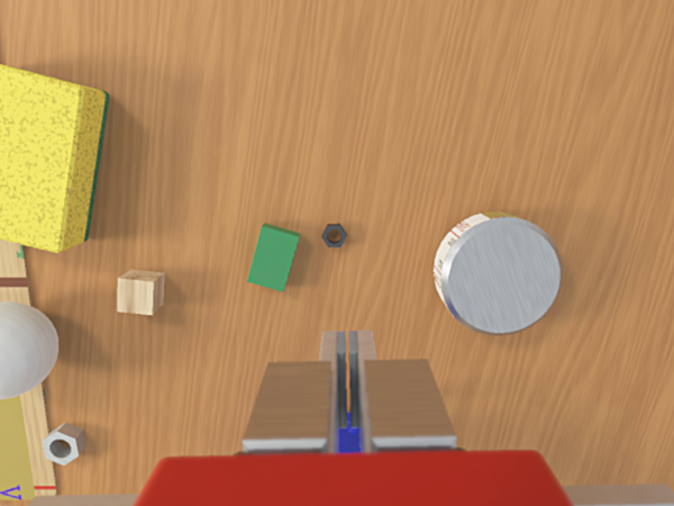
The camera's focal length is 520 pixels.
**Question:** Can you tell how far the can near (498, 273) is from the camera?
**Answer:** Roughly 35.2 cm

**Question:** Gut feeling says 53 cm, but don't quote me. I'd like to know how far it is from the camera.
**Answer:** Roughly 35.2 cm

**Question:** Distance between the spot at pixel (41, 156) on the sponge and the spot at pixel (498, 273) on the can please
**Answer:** Roughly 30.5 cm

